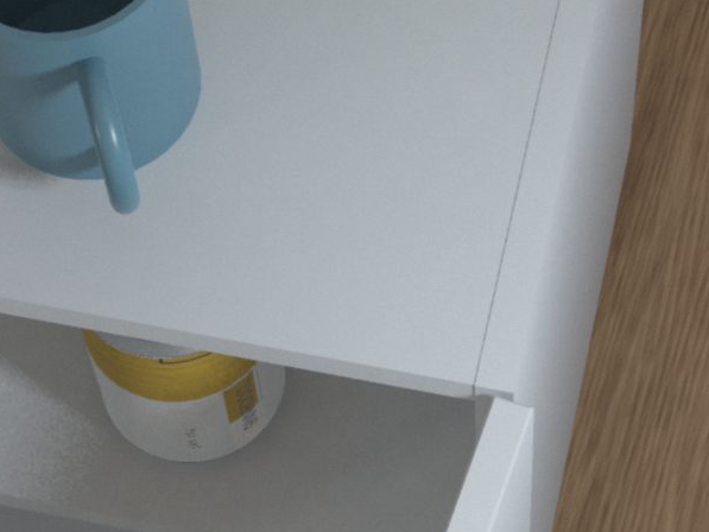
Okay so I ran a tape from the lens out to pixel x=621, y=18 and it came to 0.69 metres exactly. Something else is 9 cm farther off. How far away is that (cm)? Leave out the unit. 78
